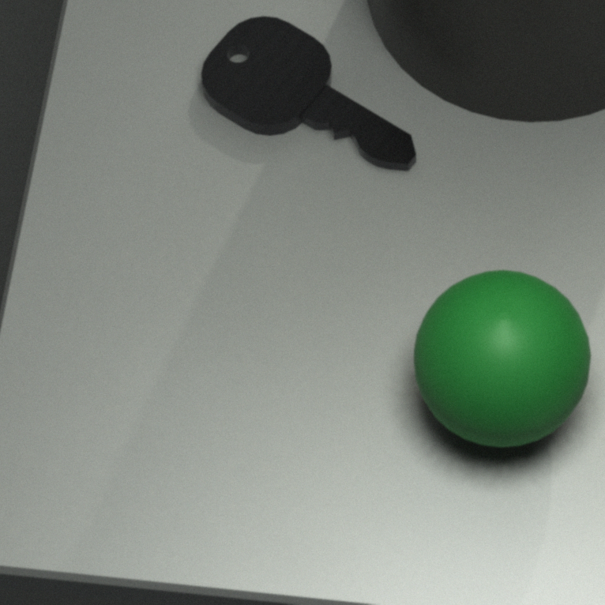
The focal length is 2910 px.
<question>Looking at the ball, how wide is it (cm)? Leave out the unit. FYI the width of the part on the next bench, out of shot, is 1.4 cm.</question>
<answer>2.8</answer>
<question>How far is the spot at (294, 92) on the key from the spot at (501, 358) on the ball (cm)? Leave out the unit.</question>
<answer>7.8</answer>
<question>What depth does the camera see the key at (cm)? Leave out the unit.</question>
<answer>51</answer>
